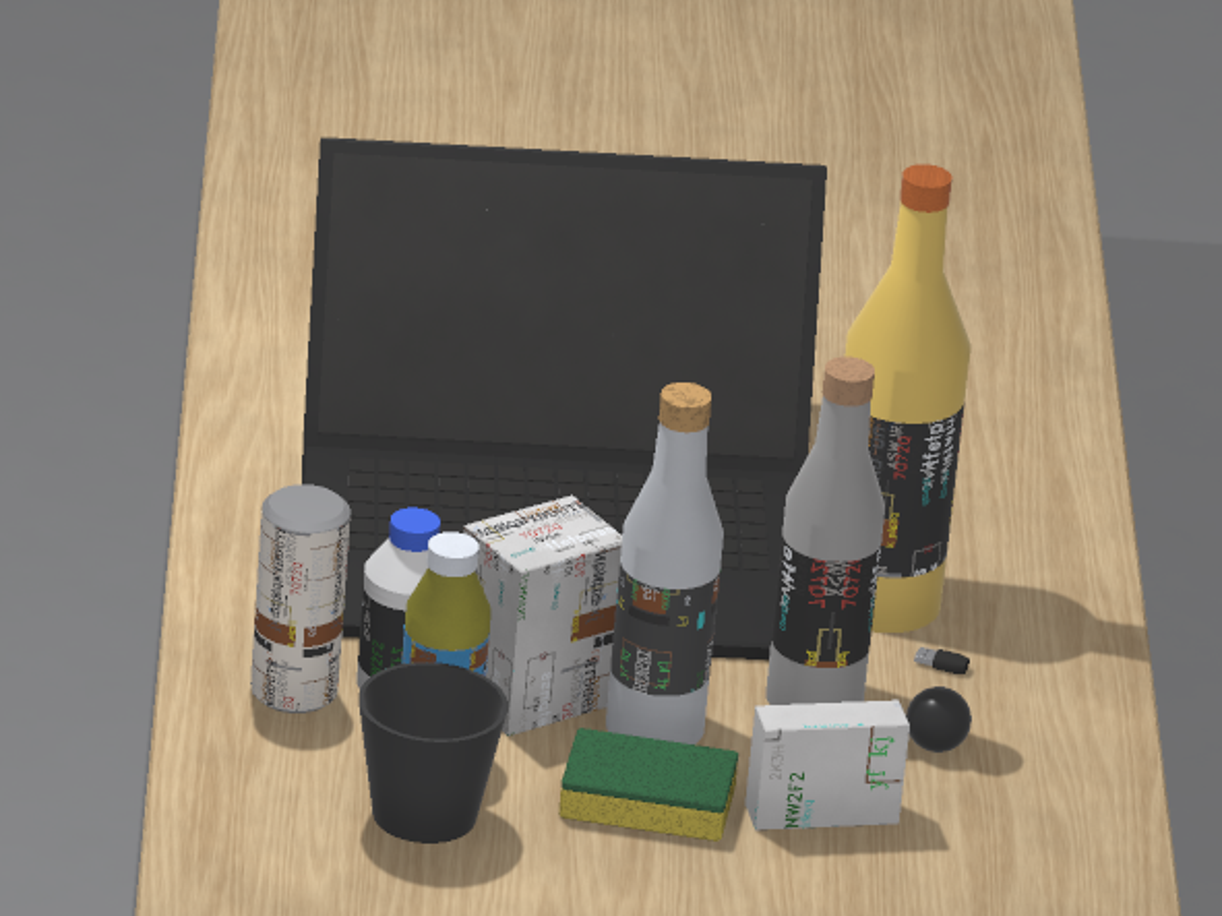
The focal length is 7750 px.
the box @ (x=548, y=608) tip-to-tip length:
0.13 m
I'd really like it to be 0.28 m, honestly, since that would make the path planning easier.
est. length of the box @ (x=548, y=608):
0.13 m
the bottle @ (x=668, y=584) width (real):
0.06 m
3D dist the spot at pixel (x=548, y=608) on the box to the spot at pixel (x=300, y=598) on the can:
0.15 m
